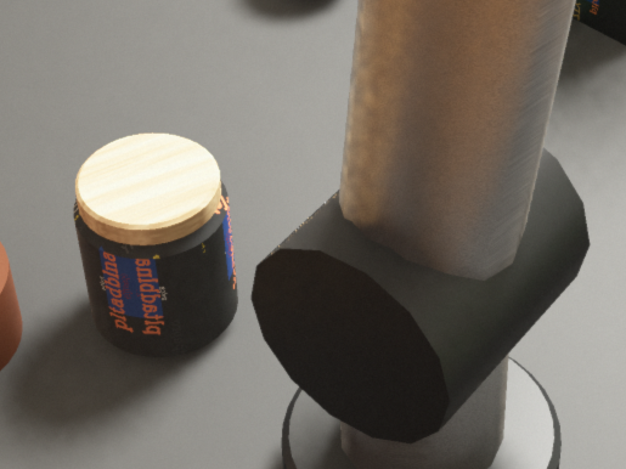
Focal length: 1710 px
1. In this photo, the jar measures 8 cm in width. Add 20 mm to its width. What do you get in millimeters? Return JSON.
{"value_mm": 100}
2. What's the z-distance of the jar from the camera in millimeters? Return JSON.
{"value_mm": 888}
